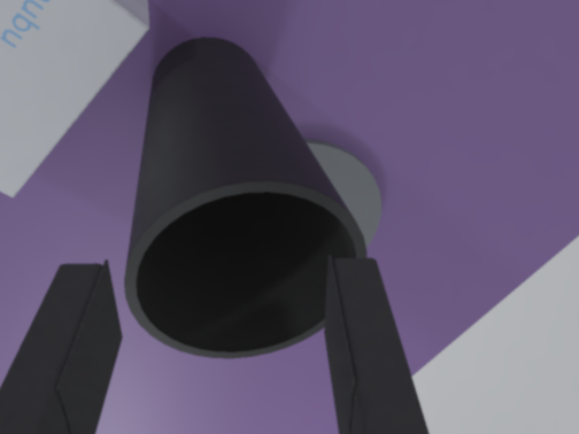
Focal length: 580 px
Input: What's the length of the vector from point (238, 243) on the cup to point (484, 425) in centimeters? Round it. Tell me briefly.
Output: 207 cm or so.
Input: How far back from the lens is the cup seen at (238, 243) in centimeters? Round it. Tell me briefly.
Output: Maybe 21 cm.
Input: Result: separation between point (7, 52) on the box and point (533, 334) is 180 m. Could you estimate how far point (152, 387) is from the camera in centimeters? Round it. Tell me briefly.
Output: Around 36 cm.
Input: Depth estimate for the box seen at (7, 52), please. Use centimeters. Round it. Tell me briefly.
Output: Approximately 18 cm.
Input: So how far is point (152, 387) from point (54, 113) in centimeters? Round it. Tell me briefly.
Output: Looks like 21 cm.
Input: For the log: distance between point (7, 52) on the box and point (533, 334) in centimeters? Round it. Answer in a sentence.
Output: I think there's been a mix-up: it looks like 179 cm, not 180 m.
